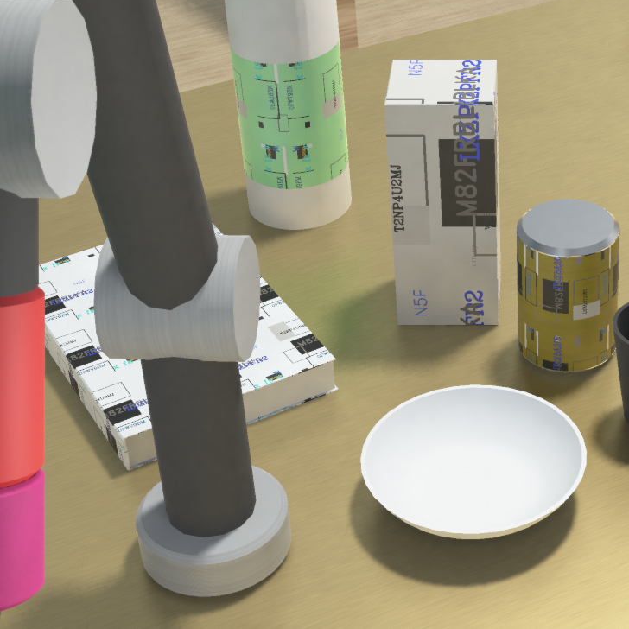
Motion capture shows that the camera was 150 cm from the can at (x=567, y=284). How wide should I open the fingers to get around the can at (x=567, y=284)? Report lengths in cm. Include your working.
Distance ~ 150.0 cm (your figure)
Endpoints: (517, 285), (618, 285)
Size in the image = 618 - 517 = 101 px
Focal length ~ 1640 px
Actual size = distance * size in the image / focal length = 150.0 * 101 / 1640 = 9.2 cm
